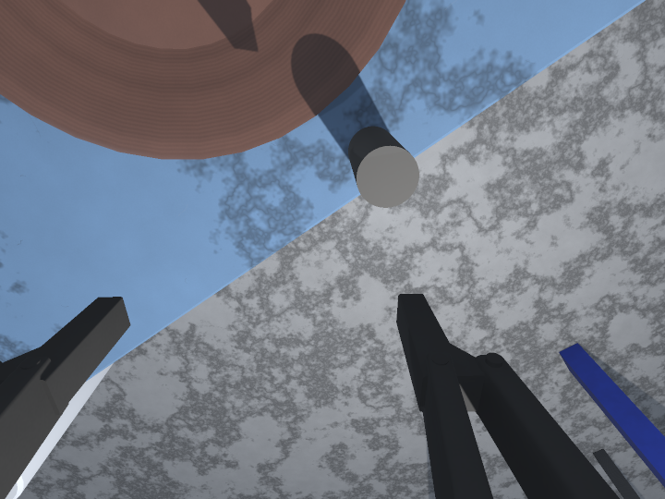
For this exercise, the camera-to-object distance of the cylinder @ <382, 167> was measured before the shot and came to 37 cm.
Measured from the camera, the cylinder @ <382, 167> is 37 cm away.
